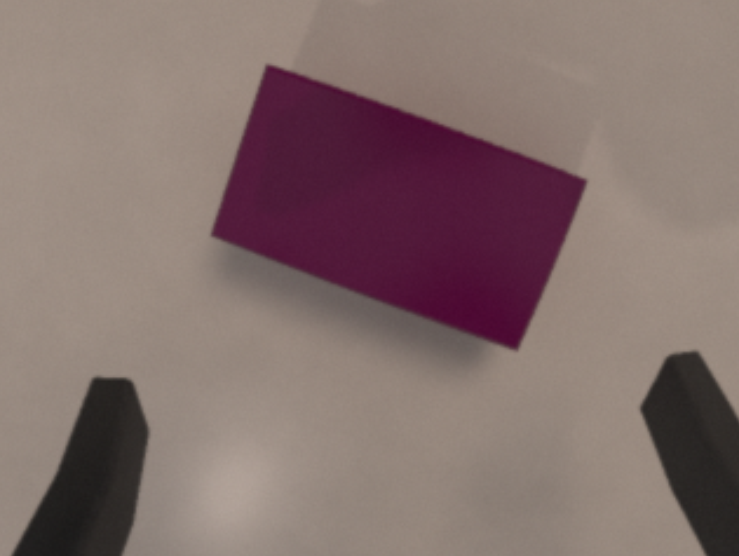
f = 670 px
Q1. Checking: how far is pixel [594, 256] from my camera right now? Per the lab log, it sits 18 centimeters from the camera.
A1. The camera is 18 centimeters from pixel [594, 256].

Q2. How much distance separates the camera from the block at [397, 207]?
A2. 15.3 centimeters.

